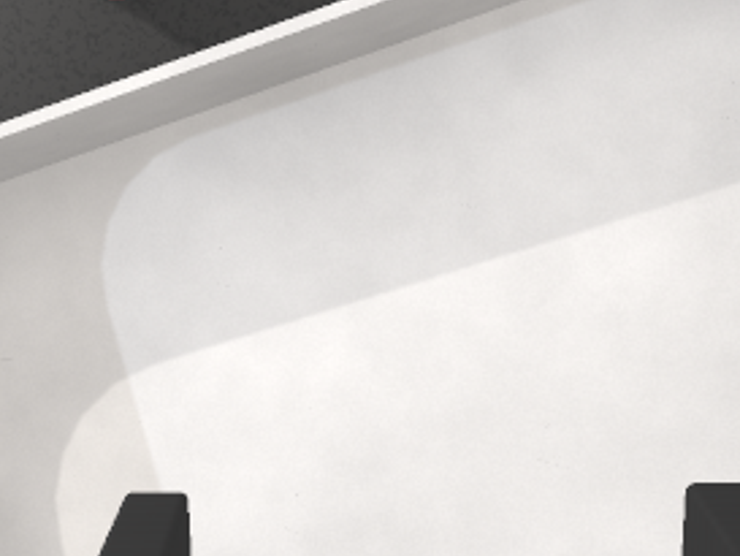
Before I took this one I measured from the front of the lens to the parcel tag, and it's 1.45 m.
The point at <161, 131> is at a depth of 0.31 m.
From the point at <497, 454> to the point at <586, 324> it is 0.04 m.
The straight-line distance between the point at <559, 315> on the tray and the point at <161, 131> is 0.12 m.
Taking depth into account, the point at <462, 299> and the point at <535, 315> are 0.02 m apart.
